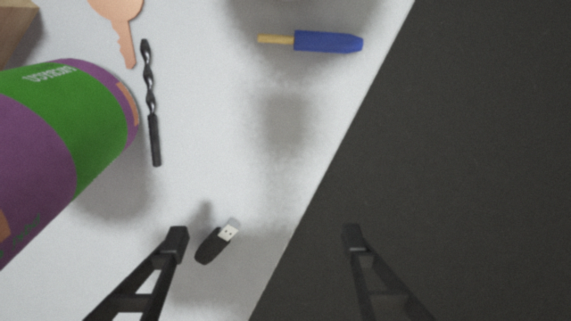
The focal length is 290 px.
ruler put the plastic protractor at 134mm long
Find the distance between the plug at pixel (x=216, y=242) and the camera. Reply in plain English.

The depth is 185mm.

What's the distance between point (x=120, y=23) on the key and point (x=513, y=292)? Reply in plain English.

About 1634mm.

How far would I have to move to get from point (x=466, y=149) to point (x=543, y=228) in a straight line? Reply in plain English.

The distance is about 521mm.

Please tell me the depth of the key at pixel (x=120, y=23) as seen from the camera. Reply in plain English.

The depth is 135mm.

